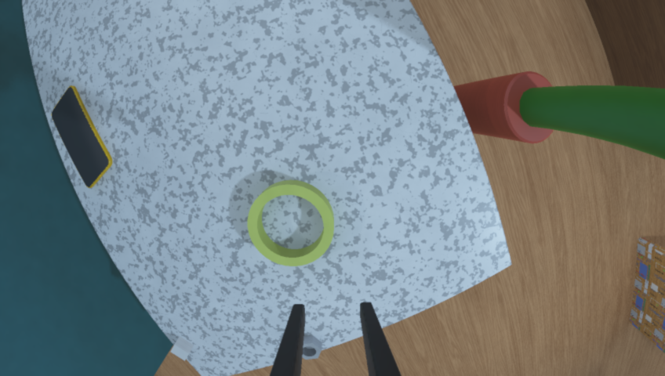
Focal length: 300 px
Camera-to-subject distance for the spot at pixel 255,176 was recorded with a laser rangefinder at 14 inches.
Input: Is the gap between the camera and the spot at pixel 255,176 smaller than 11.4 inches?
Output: no
